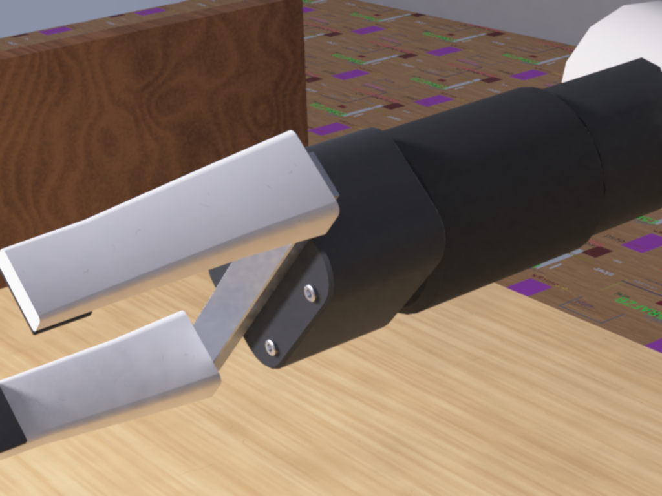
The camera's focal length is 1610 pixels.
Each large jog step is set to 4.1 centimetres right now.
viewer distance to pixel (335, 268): 44.1 centimetres.
